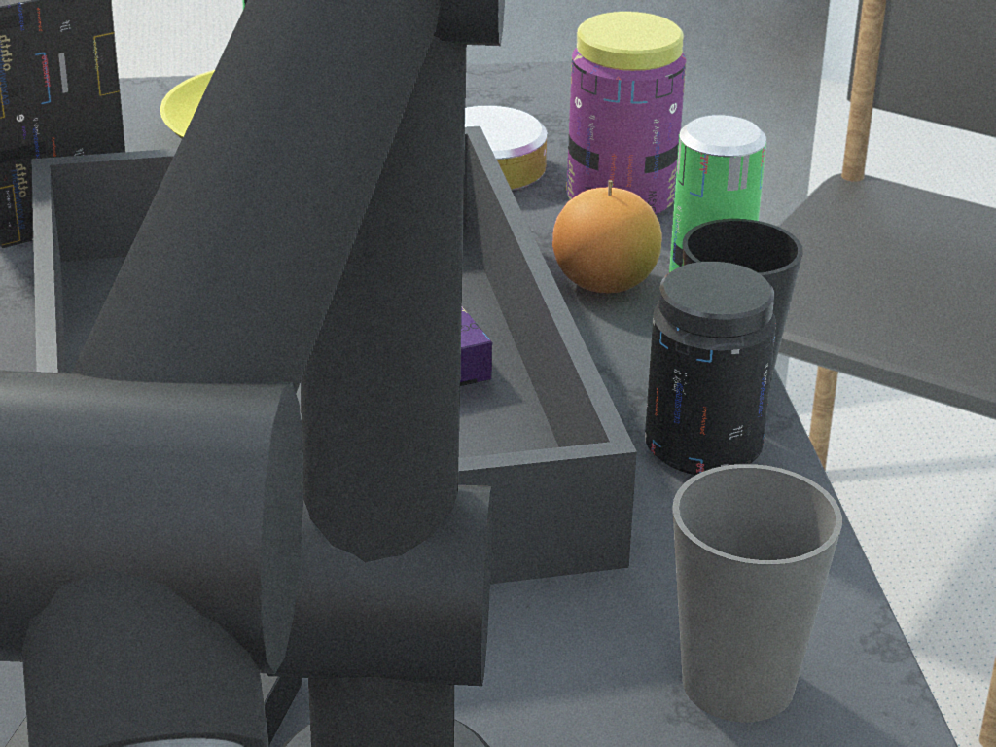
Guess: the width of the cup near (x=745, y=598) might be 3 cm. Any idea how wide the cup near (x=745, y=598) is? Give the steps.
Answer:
Depth ≈ 90.4 cm
Edges: (678, 596), (823, 588)
Apparent size = √((823 − 678)² + (596 − 588)²) = 145 px
Focal length ≈ 1940 px
Actual size = depth × apparent size ÷ focal length = 90.4 × 145 ÷ 1940 = 6.8 cm
